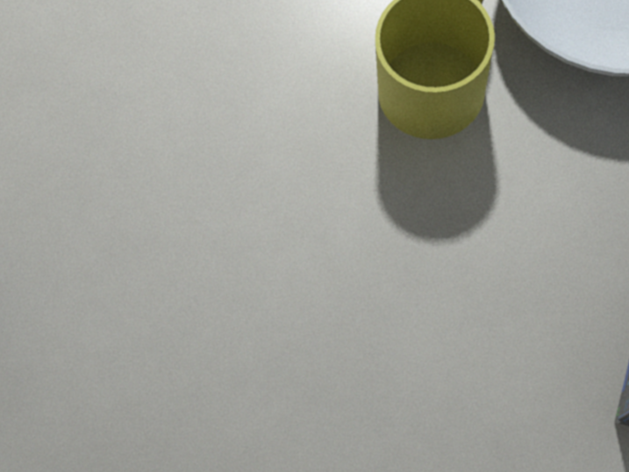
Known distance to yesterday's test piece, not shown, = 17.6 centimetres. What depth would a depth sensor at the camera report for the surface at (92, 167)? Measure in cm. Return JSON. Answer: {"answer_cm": 73.1}
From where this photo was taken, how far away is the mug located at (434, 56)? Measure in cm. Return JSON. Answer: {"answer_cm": 72.9}
